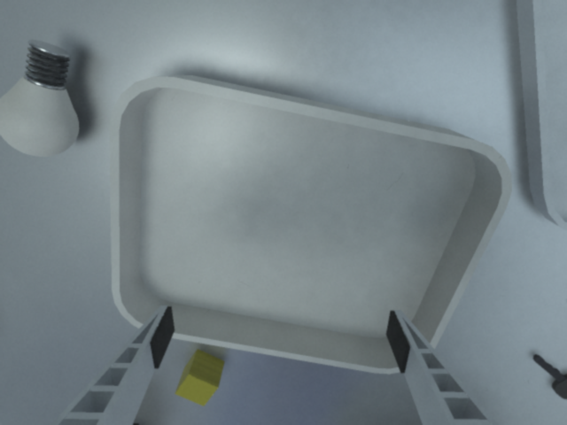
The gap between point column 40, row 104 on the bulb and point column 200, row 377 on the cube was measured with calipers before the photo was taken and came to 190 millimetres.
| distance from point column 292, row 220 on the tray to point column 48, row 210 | 152 millimetres. |
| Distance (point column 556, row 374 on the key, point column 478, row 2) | 259 millimetres. |
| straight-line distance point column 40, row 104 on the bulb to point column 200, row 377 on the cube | 190 millimetres. |
